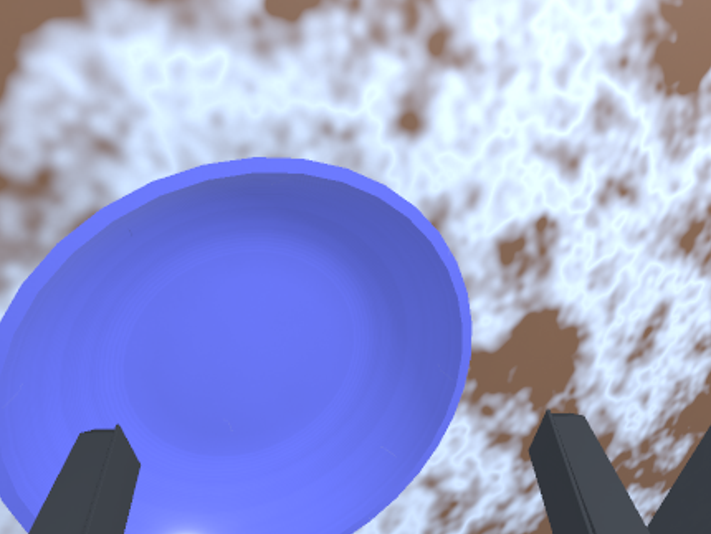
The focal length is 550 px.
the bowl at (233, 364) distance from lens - 5.7 inches
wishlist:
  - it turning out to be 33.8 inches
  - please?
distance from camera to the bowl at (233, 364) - 5.7 inches
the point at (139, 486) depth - 5.5 inches
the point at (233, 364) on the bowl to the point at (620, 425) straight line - 6.9 inches
